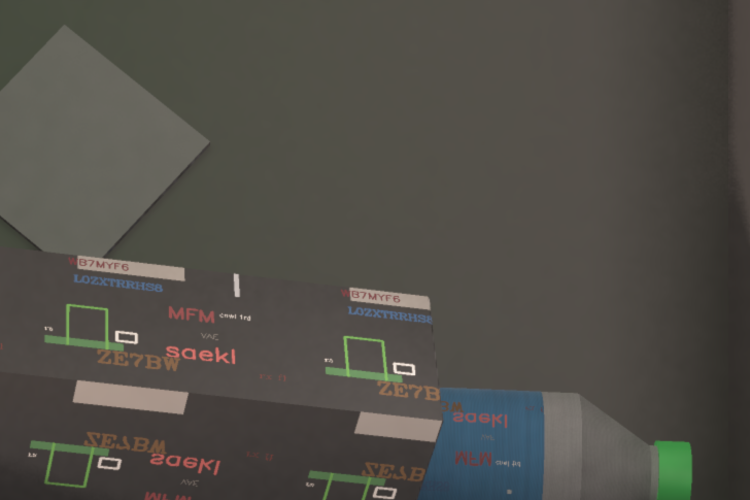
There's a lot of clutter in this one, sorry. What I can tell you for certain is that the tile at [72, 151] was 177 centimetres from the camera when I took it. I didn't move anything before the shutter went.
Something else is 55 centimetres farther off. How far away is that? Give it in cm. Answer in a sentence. That would be 232 centimetres.
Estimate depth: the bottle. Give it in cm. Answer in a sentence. It's 163 centimetres away.
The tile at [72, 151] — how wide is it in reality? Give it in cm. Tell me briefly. 11 centimetres
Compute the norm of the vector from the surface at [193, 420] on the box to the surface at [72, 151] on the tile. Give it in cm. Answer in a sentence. I get 35 centimetres.
